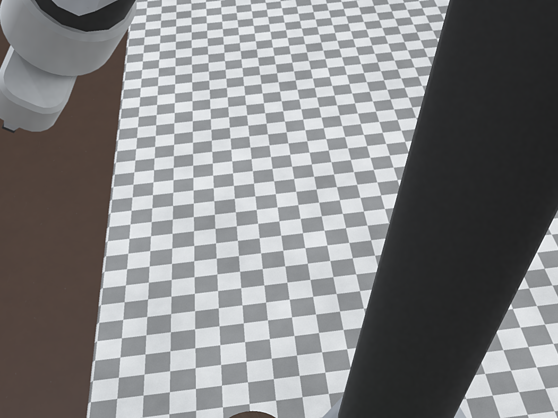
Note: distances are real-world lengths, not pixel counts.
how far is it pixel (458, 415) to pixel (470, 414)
The vector from pixel (458, 415) to pixel (470, 414) has a length of 6.7 inches.
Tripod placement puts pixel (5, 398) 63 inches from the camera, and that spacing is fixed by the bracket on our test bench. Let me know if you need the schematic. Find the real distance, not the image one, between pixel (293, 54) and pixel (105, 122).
A straight line from pixel (293, 54) to pixel (105, 122) would be 50.7 inches long.
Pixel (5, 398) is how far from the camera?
The camera is separated from pixel (5, 398) by 63 inches.
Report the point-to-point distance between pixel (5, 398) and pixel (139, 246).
The vector from pixel (5, 398) to pixel (139, 246) has a length of 36 inches.
